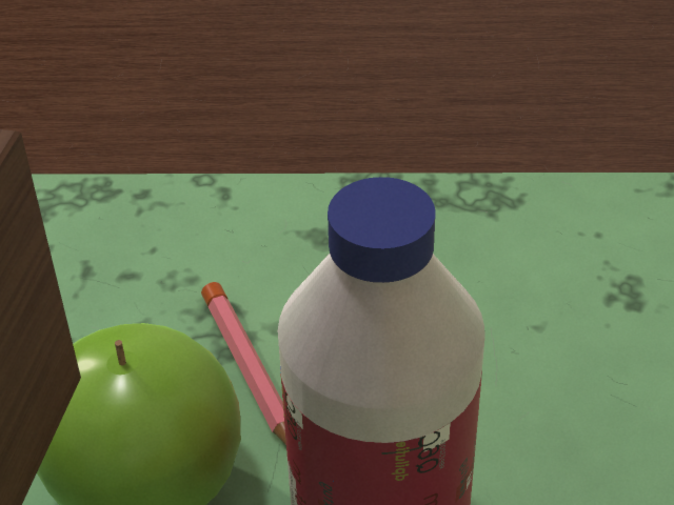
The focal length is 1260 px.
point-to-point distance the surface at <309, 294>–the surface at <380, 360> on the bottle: 1.2 in
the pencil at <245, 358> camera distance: 20 in
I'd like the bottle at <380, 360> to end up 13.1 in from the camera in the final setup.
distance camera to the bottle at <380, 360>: 14 in
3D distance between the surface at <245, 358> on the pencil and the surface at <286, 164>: 61.8 in
